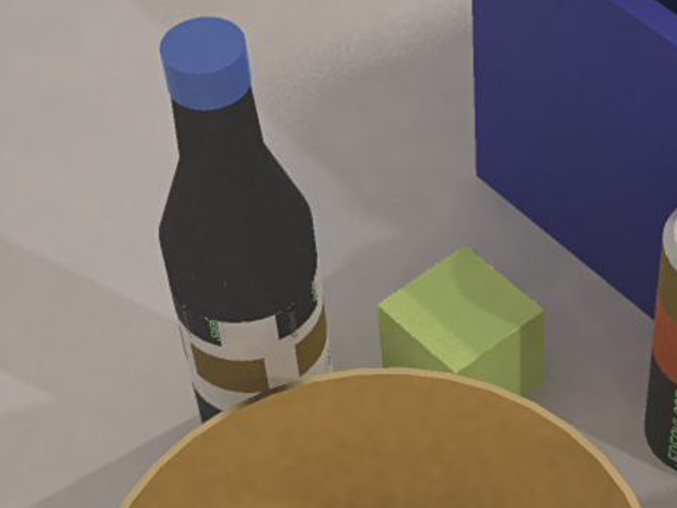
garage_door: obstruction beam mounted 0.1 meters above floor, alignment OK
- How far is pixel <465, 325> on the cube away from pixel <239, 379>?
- 0.11 meters
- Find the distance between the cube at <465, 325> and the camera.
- 0.74 meters
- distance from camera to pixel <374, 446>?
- 0.68 meters
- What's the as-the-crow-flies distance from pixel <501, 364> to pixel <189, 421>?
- 0.15 meters
